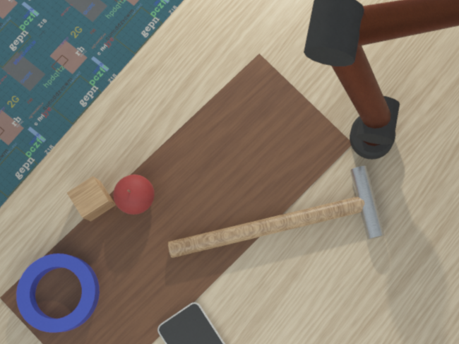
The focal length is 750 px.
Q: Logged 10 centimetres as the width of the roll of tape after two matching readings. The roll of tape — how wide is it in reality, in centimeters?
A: 10 centimetres
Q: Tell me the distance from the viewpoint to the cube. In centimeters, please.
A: 92.6 centimetres
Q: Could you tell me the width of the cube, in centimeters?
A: 4.1 centimetres
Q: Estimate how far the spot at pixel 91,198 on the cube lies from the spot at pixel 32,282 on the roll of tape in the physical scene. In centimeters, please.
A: 12.5 centimetres
